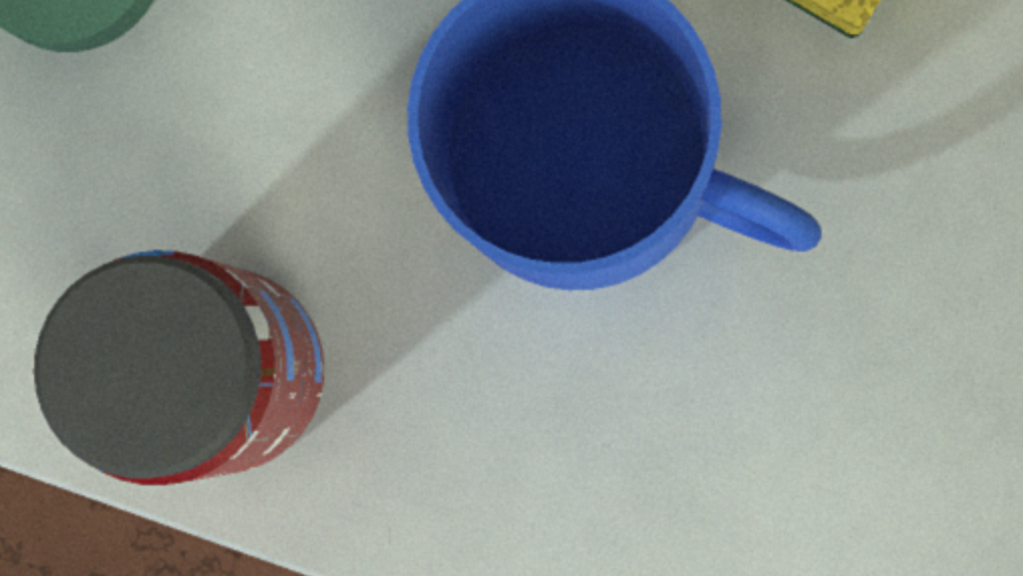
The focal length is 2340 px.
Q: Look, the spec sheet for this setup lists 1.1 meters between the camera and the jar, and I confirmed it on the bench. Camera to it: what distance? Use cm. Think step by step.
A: Distance ~ 110.0 cm (from the question)
Answer: 110.0 cm
